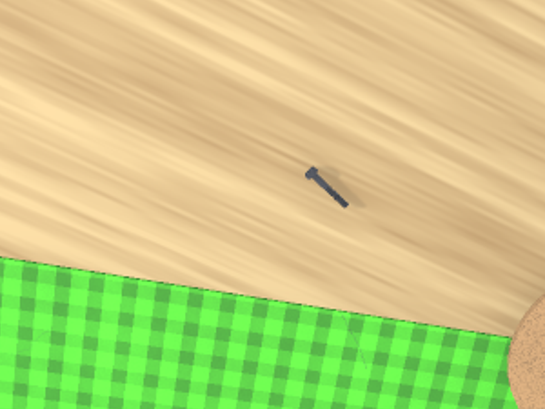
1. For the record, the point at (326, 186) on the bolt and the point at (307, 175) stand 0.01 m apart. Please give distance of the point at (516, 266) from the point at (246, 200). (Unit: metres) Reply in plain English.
The vector from the point at (516, 266) to the point at (246, 200) has a length of 0.13 m.
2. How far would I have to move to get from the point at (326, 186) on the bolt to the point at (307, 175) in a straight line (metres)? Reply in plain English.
The 3D distance between the point at (326, 186) on the bolt and the point at (307, 175) comes to 0.01 m.
